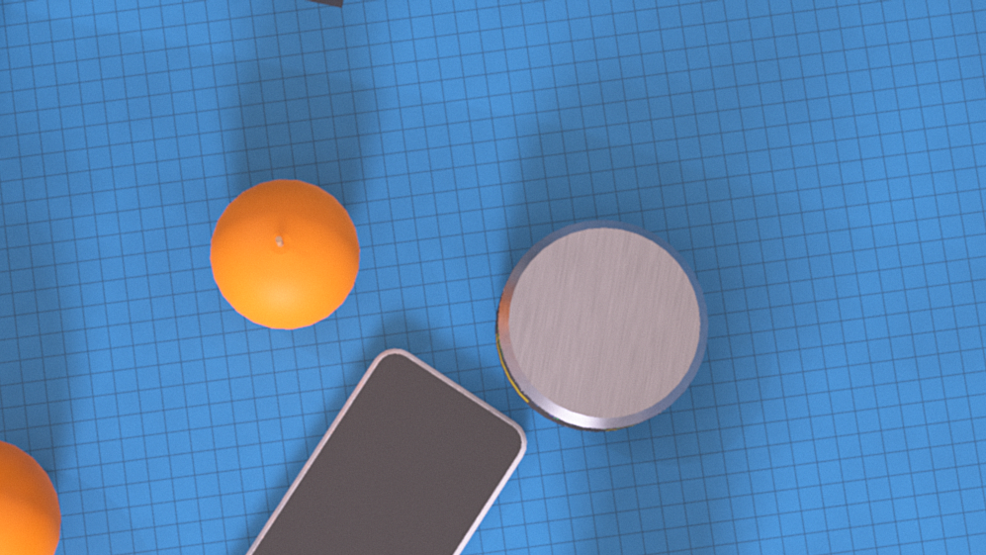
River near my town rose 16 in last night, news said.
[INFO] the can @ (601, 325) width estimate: 3.4 in
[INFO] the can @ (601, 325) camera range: 27.6 in
